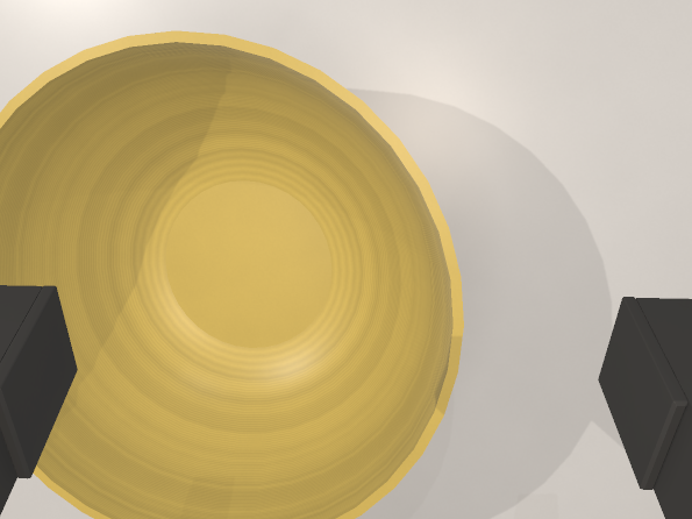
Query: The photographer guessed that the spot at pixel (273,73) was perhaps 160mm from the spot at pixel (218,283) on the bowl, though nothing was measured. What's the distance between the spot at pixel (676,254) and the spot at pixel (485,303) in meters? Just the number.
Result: 0.067
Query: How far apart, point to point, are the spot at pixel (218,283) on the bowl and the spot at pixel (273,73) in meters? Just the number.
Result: 0.093
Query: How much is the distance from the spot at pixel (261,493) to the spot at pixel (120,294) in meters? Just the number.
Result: 0.091
